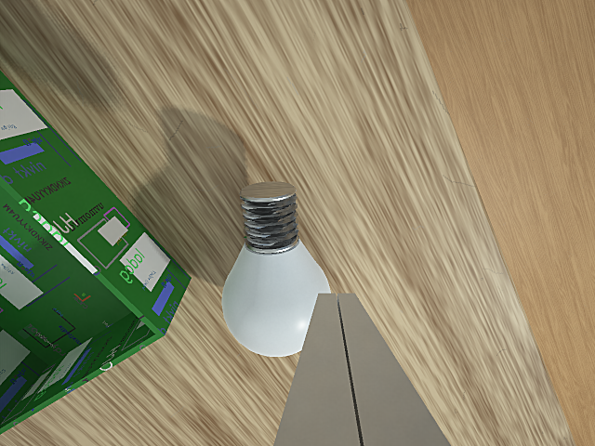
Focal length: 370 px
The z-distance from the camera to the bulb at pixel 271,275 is 16cm.
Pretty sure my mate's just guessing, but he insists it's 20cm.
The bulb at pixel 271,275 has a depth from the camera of 16cm.
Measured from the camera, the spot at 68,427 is 26cm away.
